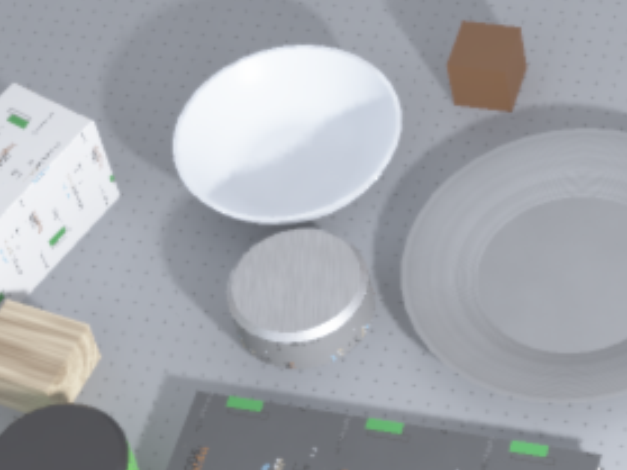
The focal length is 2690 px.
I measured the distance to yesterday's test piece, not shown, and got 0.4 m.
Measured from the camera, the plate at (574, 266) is 1.59 m away.
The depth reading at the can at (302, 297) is 1.57 m.
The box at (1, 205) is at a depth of 1.61 m.
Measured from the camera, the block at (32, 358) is 1.58 m away.
